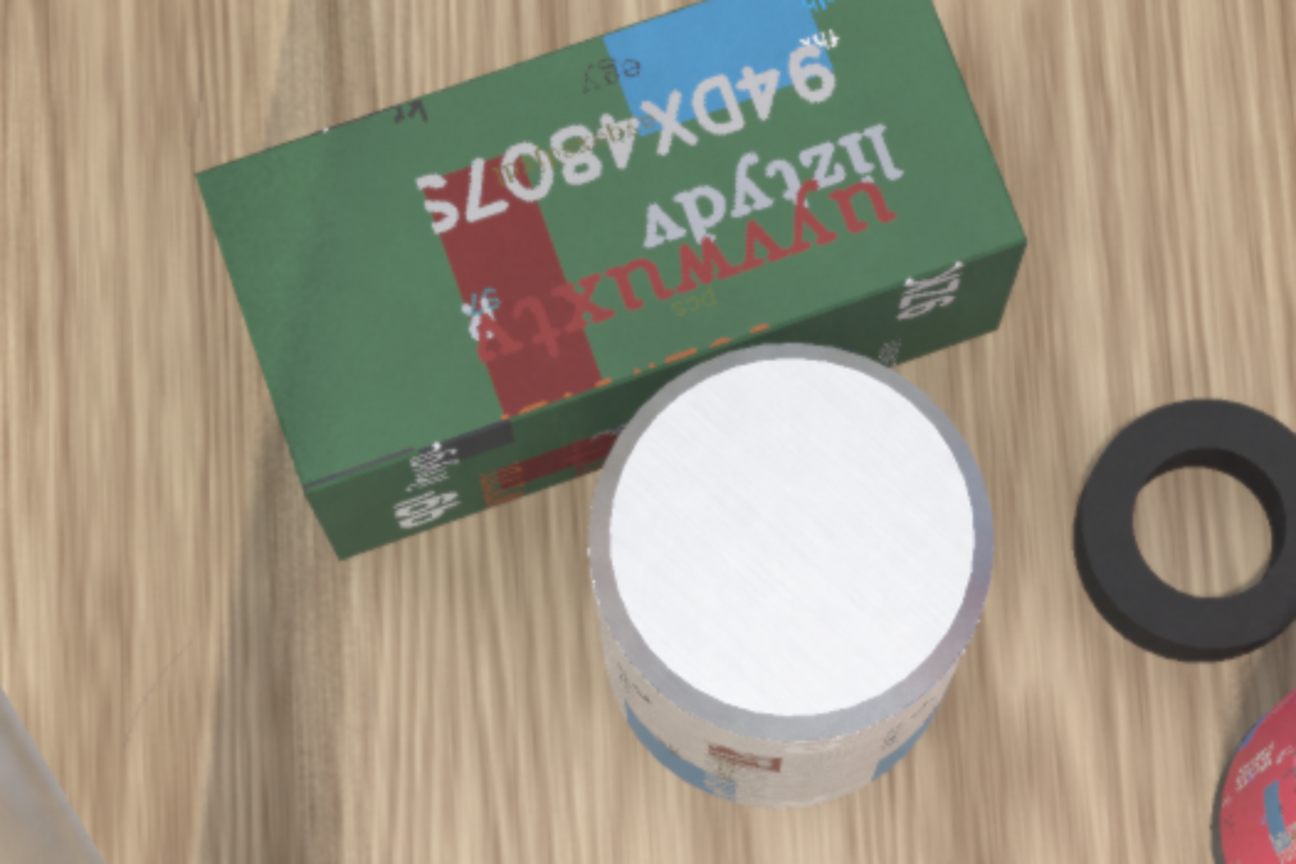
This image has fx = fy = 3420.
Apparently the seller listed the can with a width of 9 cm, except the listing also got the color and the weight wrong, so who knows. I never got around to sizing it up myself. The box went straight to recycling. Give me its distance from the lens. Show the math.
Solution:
Physical size ≈ 7.3 cm
Opposite edges: (599, 481), (957, 660)
Size in the image = √((957 - 599)² + (660 - 481)²) = 400 px
Depth = focal length · physical size / size in the image = 3420 · 7.3 / 400 = 62.4 cm
